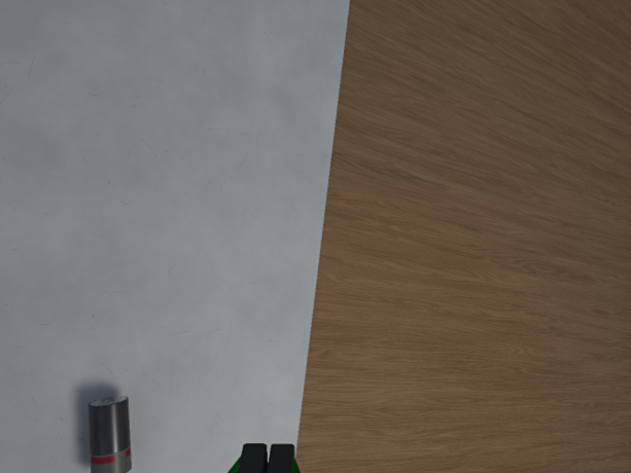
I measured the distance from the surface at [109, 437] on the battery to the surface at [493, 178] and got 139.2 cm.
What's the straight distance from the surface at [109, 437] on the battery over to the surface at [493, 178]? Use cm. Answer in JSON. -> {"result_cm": 139.2}
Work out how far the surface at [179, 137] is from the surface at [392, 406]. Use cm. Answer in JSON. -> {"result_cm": 102.9}
